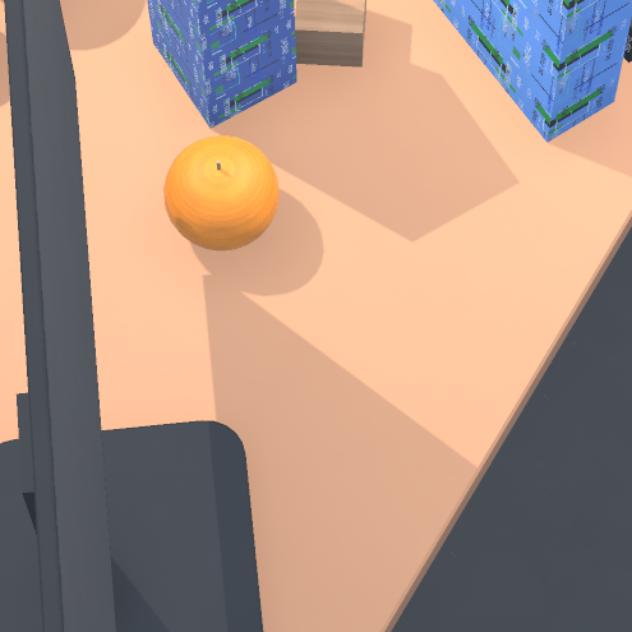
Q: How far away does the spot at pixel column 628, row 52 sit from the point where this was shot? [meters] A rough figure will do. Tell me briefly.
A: Estimated at 1.7 meters.
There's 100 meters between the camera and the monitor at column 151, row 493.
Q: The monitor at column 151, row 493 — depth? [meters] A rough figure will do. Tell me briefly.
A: That 100 meters doesn't fit this picture. I'd estimate 1.6 meters.
